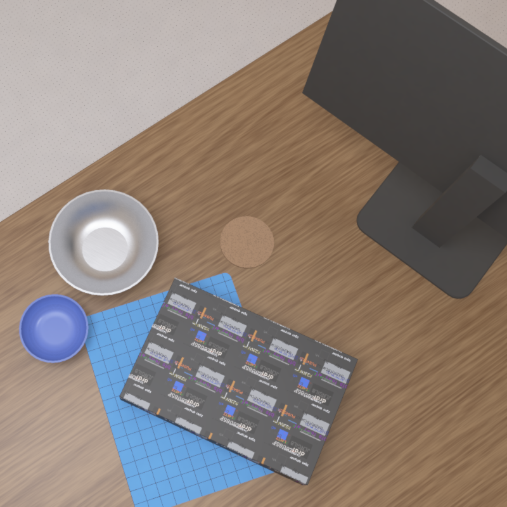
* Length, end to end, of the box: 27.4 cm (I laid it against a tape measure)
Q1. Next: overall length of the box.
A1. 27.4 cm.

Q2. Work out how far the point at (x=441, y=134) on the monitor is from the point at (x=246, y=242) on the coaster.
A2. Approximately 32.6 cm.

